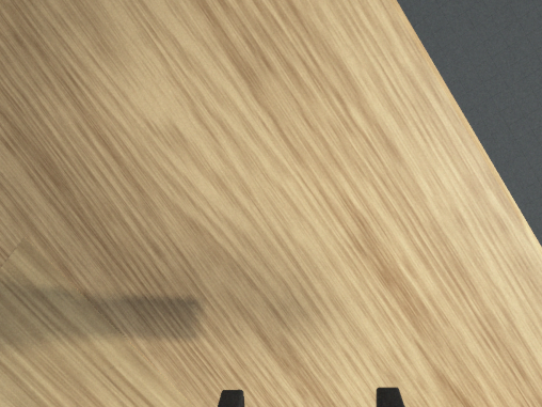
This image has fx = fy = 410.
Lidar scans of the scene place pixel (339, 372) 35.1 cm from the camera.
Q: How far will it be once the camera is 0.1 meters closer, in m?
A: 0.251
